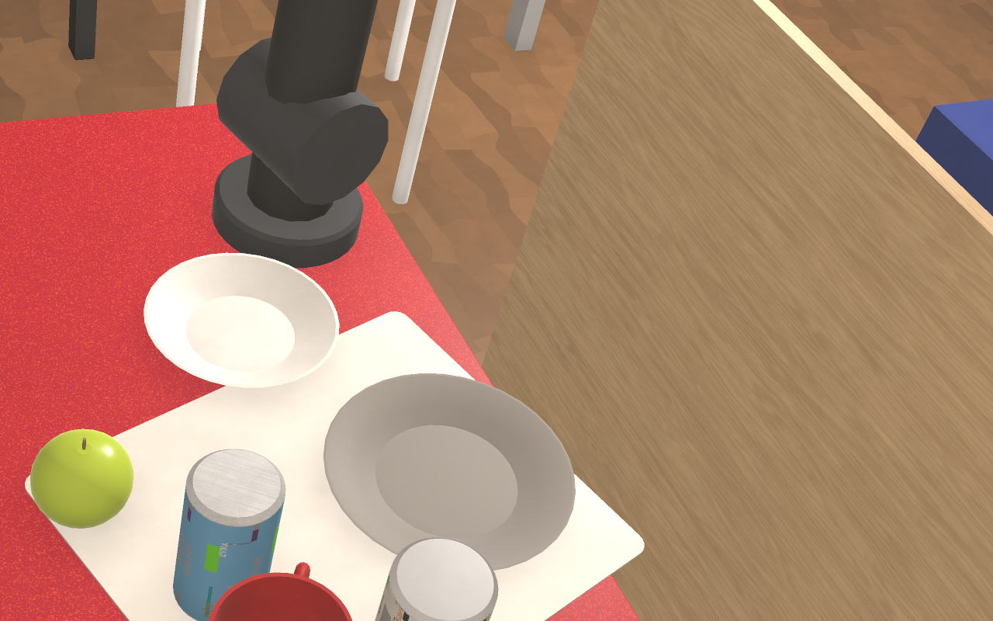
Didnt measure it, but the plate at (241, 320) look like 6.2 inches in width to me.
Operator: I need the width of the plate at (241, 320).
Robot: I'd put it at 6.4 inches.
